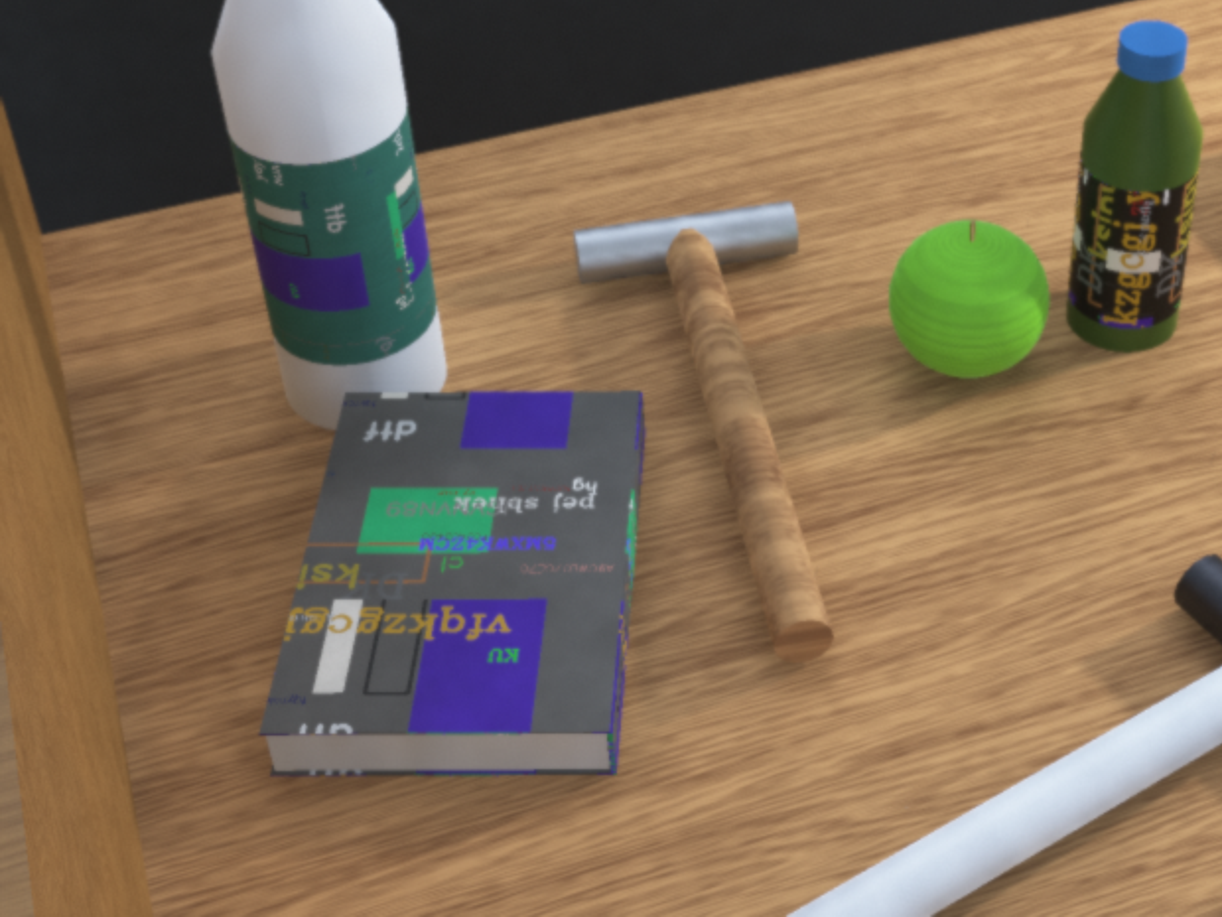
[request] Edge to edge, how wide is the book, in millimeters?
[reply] approx. 136 millimeters
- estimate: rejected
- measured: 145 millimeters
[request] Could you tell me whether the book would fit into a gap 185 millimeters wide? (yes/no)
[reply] yes
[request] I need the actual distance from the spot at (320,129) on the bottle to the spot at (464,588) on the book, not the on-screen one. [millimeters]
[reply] approx. 210 millimeters
